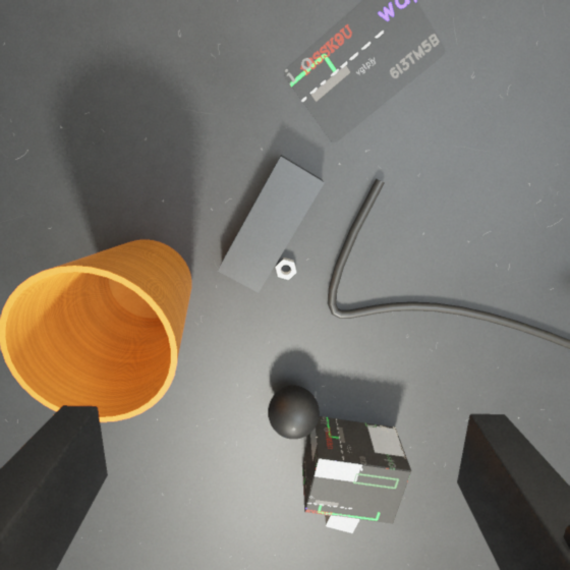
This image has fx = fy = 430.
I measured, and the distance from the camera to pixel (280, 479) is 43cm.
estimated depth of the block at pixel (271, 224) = 31.7cm.
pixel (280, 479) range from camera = 43cm.
